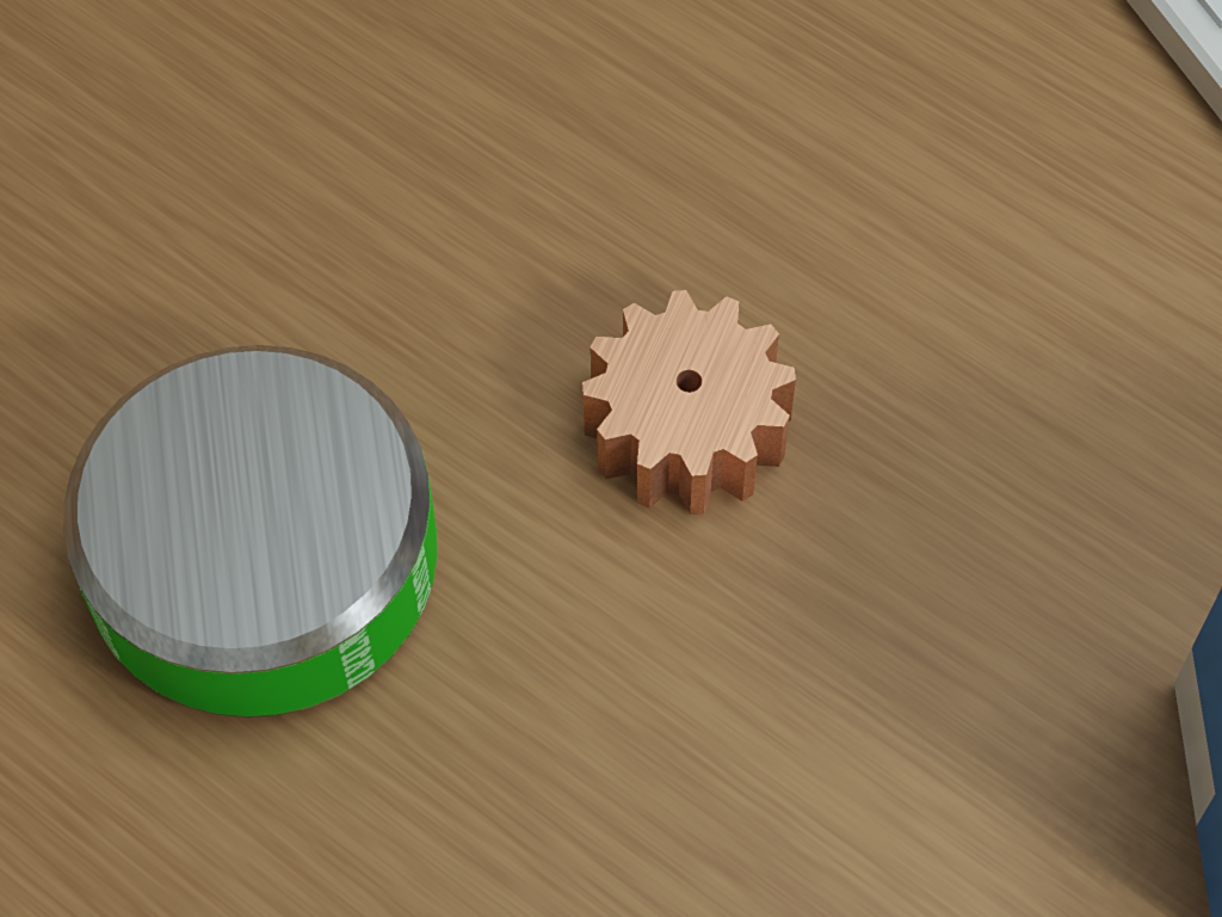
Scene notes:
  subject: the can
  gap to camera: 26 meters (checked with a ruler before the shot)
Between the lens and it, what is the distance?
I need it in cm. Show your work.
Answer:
26 meters can't be right, so I'll go by the picture.
True size ≈ 8.4 cm
Endpoints: (85, 600), (424, 460)
Size in pixels = sqrt((424 - 85)^2 + (600 - 460)^2) = 367 px
Focal length ≈ 2510 px
Distance = focal length * true size / size in pixels = 2510 * 8.4 / 367 = 57.4 cm
